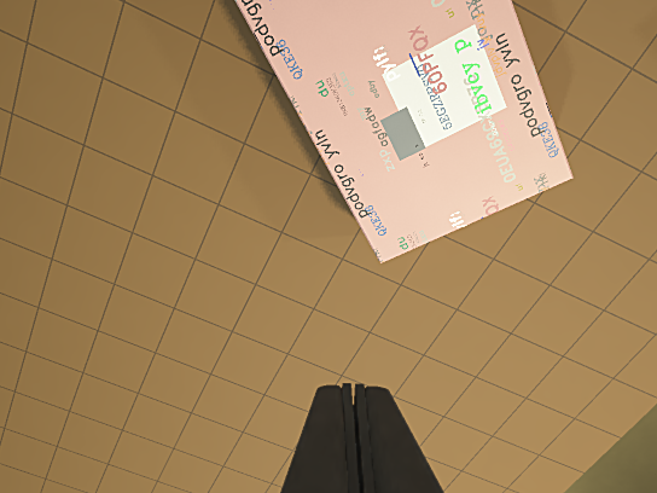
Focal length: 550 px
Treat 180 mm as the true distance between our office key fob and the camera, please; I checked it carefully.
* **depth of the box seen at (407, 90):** 249 mm.
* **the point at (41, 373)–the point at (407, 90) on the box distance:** 306 mm.
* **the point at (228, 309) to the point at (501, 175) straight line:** 181 mm.
